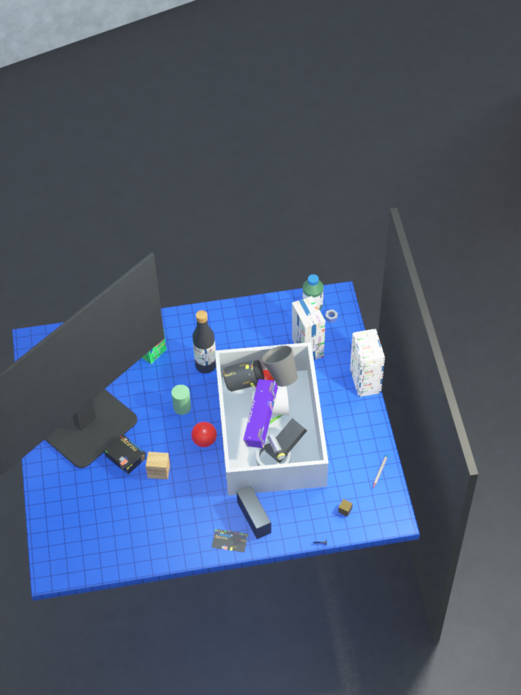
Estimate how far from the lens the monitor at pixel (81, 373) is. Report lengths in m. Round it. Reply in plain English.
Depth: 3.4 m.
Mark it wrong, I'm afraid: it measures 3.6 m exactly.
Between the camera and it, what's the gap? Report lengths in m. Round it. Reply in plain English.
According to the information above, 3.6 m.
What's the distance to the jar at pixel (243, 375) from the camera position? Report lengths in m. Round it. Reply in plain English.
The camera is 3.8 m from the jar at pixel (243, 375).
